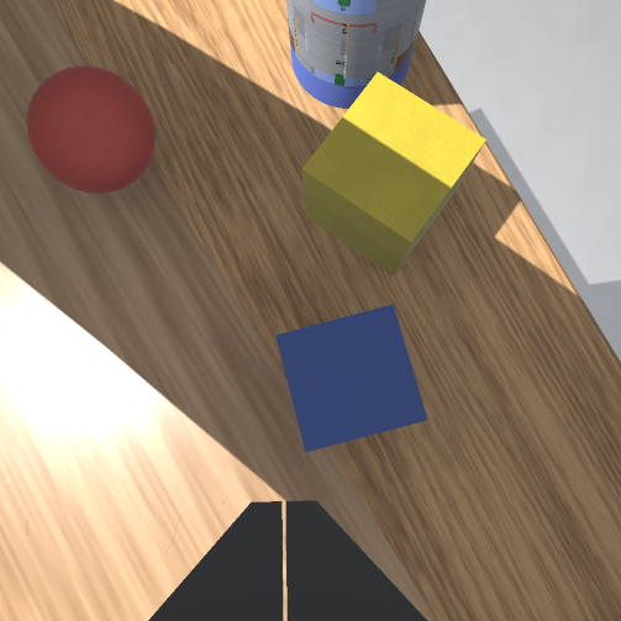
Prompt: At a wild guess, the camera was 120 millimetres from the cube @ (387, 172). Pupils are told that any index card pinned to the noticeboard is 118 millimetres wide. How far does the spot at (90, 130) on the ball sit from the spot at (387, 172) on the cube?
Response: 95 millimetres

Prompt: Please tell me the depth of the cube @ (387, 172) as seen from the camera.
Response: 166 millimetres

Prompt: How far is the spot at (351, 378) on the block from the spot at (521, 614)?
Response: 100 millimetres

